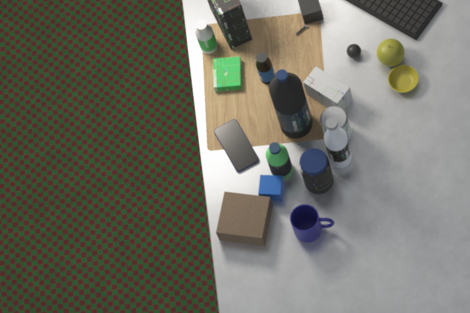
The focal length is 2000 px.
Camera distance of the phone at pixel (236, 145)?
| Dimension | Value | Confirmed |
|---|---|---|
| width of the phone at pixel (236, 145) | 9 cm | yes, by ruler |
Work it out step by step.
True size ≈ 9.0 cm (from the question)
Edge pixels: (225, 152), (247, 139)
Size in pixels = √((247 − 225)² + (152 − 139)²) = 26 px
Depth = focal length × true size / size in pixels = 2000 × 9.0 / 26 = 692.3 cm
